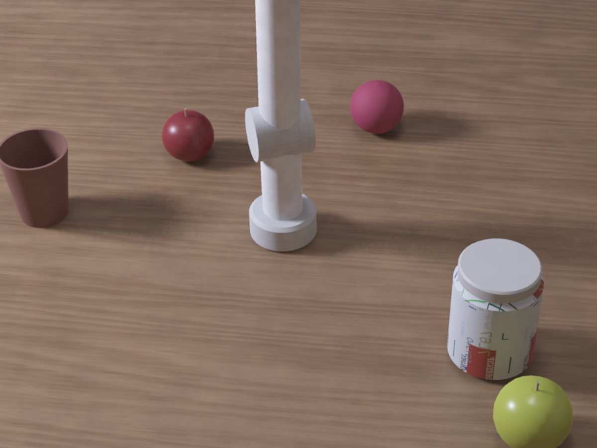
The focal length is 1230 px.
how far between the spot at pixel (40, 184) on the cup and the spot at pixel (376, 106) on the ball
41.6 centimetres.
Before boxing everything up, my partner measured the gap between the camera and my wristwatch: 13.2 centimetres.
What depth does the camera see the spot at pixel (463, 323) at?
118.1 centimetres.
